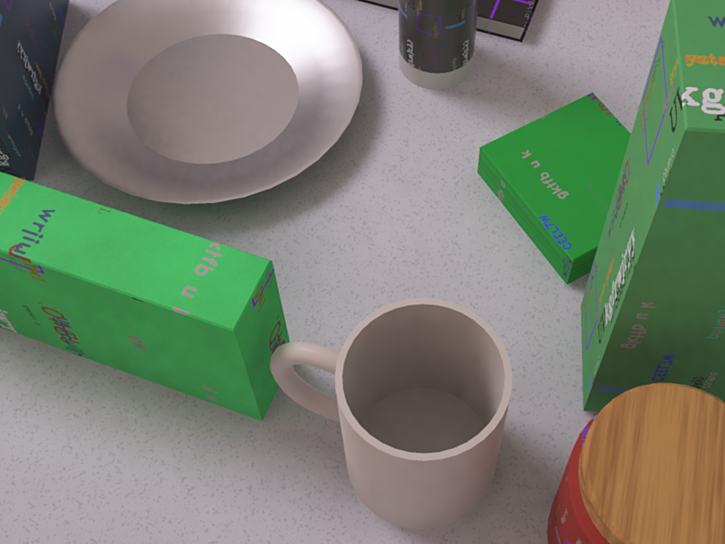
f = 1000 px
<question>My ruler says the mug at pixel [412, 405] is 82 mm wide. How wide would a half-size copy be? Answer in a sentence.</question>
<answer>It works out to 41 mm.</answer>
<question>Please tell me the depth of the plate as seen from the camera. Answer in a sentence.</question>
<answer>It's 608 mm away.</answer>
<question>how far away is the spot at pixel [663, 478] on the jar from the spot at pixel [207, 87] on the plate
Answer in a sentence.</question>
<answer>I get 369 mm.</answer>
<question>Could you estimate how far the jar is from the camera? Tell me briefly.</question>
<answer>380 mm from the camera.</answer>
